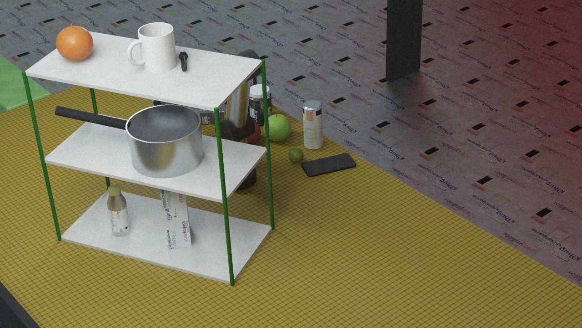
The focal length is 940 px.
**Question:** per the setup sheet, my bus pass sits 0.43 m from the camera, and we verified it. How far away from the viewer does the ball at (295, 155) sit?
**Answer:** The camera depth at the ball at (295, 155) is 2.55 m.

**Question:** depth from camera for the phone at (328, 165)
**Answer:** The phone at (328, 165) has a depth from the camera of 2.55 m.

